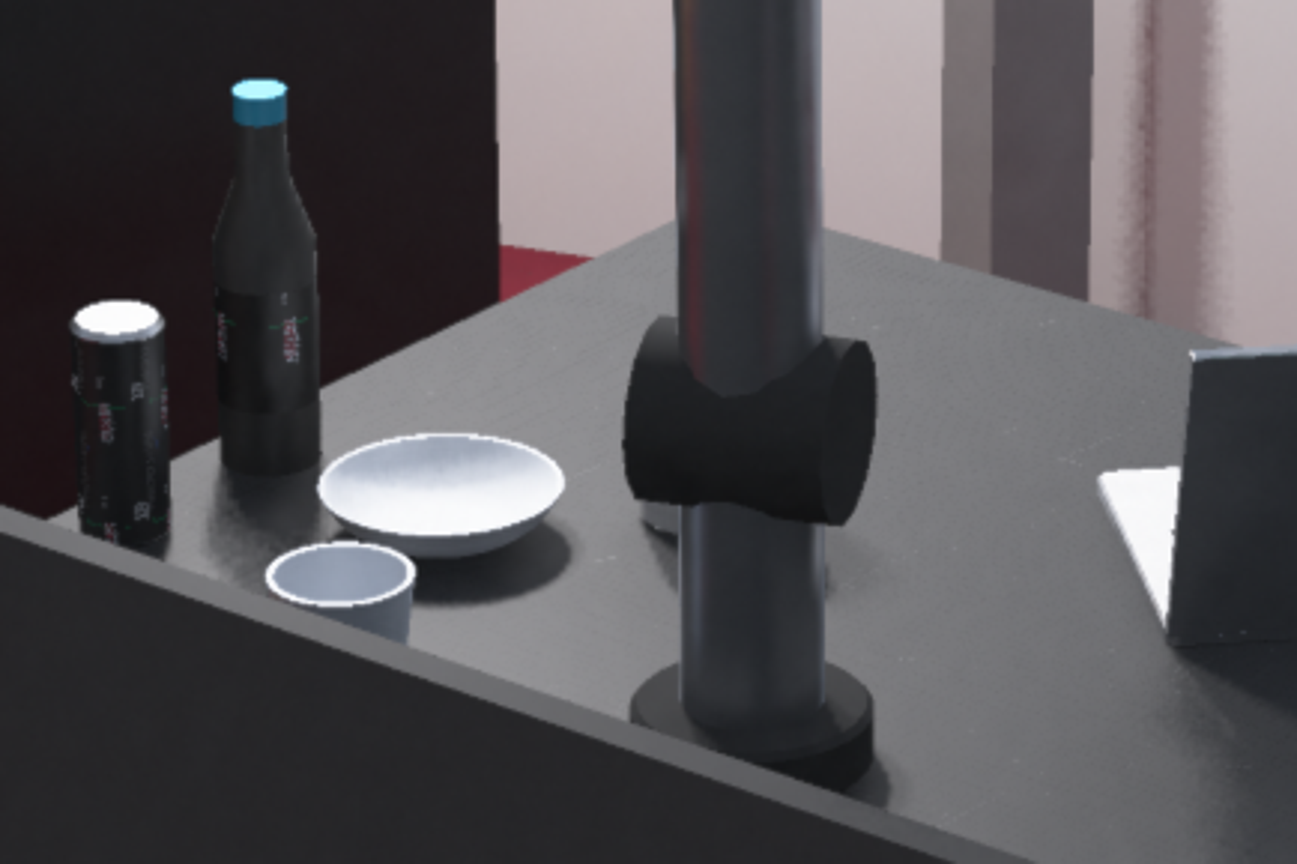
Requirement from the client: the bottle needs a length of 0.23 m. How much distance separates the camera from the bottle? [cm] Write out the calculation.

Actual span ≈ 23.6 cm
Endpoints: (258, 81), (271, 473)
Apparent span = sqrt((271 - 258)^2 + (473 - 81)^2) = 392 px
Focal length ≈ 6370 px
Distance from the camera = focal length * actual span / apparent span = 6370 * 23.6 / 392 = 383.5 cm
